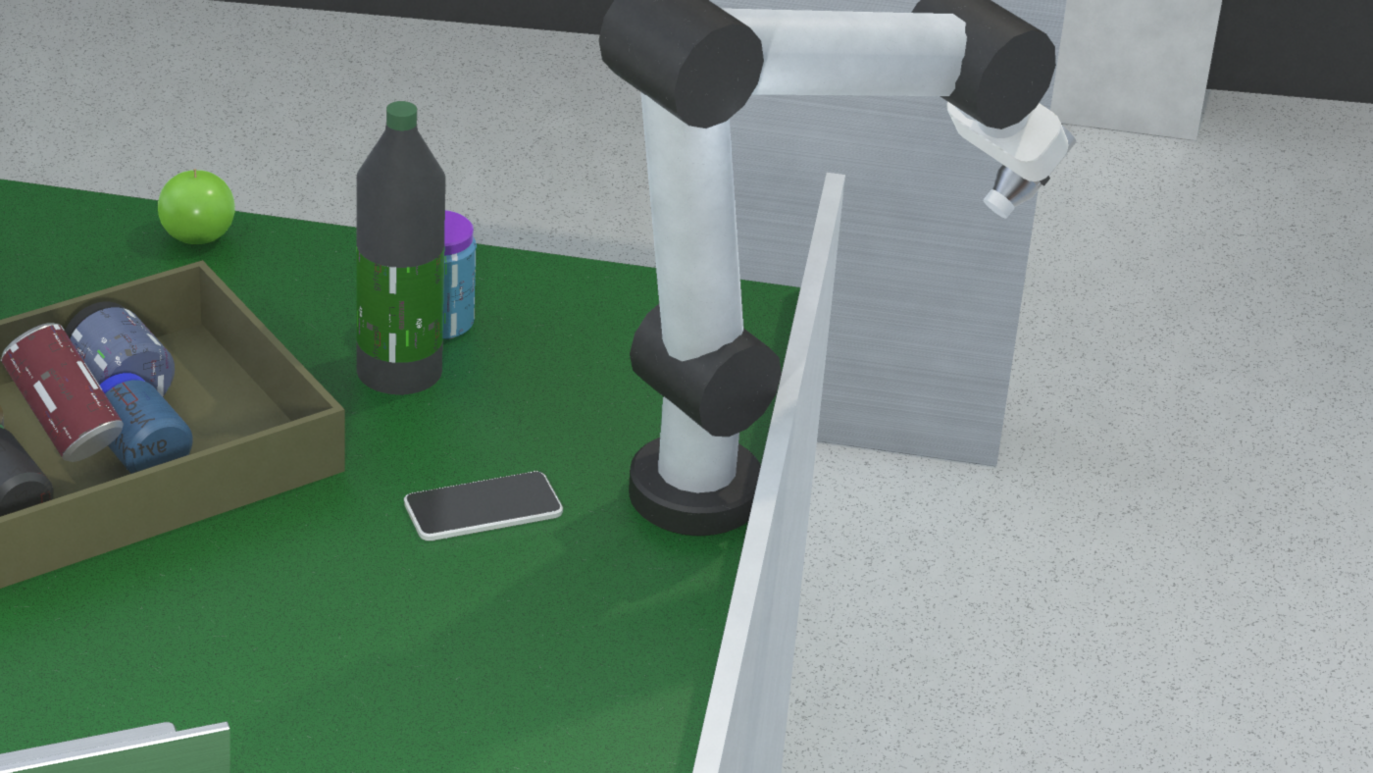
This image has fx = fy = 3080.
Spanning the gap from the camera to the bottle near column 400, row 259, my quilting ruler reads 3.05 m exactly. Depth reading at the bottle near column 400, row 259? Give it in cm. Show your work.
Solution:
Depth ≈ 305.0 cm (given)
Answer: 305.0 cm
